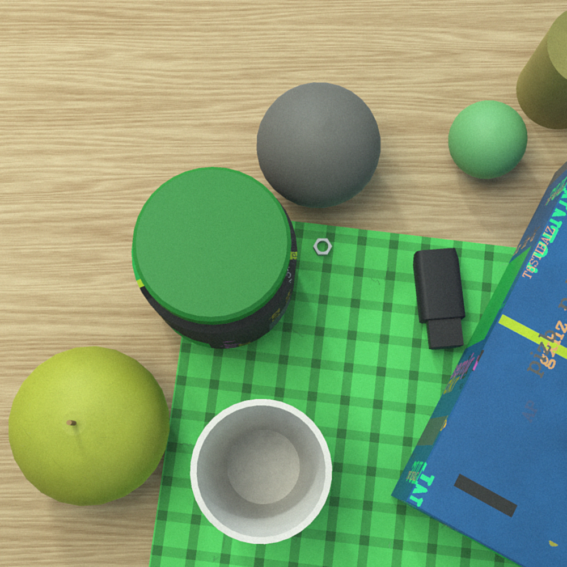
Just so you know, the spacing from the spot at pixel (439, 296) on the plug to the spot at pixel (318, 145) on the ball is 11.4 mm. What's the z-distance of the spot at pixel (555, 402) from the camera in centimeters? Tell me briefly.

Around 44.2 cm.

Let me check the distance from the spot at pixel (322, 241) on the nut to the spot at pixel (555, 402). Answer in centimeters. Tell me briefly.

Around 16.1 cm, point to point.

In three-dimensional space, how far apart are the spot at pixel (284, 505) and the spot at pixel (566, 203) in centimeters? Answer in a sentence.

They're about 22.1 cm apart.

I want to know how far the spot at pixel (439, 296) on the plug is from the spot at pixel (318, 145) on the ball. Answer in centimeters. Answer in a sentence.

I think there's been a mix-up: it looks like 11.4 cm, not 11.4 mm.

